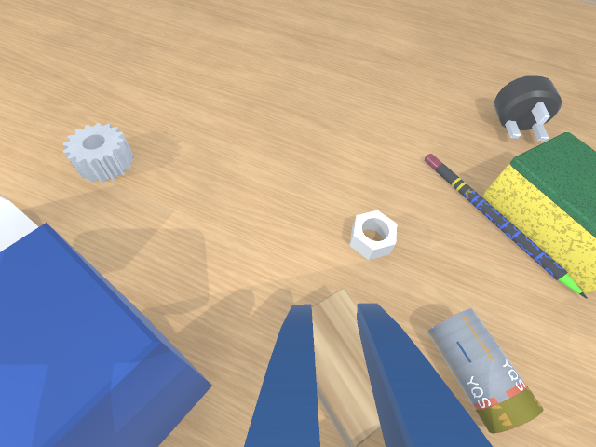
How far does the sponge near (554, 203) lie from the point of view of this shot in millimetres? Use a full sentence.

Along the camera's viewing axis, the sponge near (554, 203) is 197mm out.

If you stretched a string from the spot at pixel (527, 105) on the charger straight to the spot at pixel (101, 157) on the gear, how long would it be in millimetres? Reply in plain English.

Straight-line distance, the spot at pixel (527, 105) on the charger to the spot at pixel (101, 157) on the gear: 311mm.

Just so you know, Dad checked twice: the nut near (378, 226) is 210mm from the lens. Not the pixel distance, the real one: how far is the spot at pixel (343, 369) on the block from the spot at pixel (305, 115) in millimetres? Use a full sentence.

A straight line from the spot at pixel (343, 369) on the block to the spot at pixel (305, 115) would be 197mm long.

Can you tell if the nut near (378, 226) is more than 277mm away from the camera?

nope

